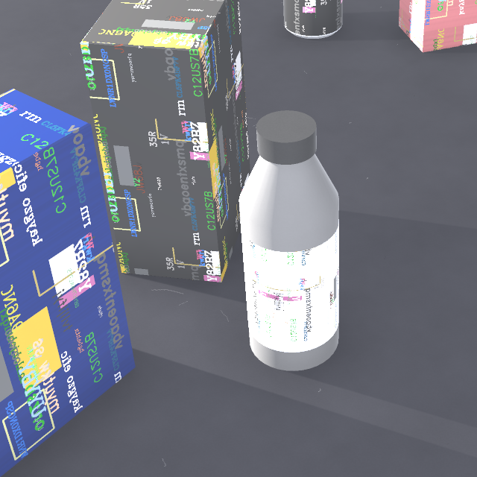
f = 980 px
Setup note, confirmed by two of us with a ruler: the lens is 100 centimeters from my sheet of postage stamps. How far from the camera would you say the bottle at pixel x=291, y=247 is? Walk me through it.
Real size ≈ 5.1 cm
Edges: (241, 240), (338, 240)
Apparent size = 338 - 241 = 97 px
Distance from the camera = focal length · real size / apparent size = 980 · 5.1 / 97 = 51.5 cm
